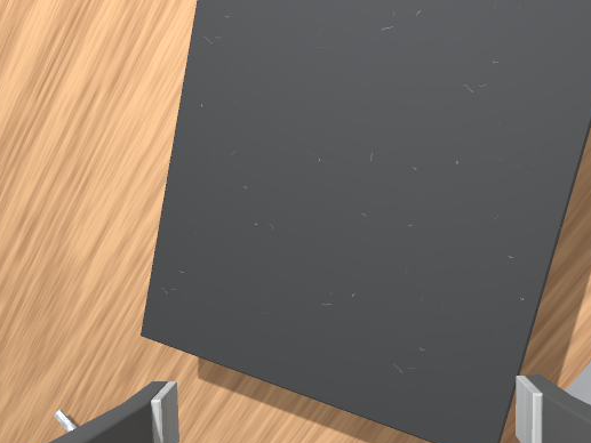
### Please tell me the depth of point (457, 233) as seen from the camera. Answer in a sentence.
The range from the camera to point (457, 233) is 178 millimeters.

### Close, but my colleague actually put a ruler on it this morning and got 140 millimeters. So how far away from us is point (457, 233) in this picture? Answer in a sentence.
The distance between the lens and point (457, 233) is 140 millimeters.

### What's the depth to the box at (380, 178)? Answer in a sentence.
The camera sees the box at (380, 178) at a depth of 147 millimeters.

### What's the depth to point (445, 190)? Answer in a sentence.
The camera is separated from point (445, 190) by 141 millimeters.

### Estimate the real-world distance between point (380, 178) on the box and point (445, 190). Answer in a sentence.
Point (380, 178) on the box and point (445, 190) are 17 millimeters apart.

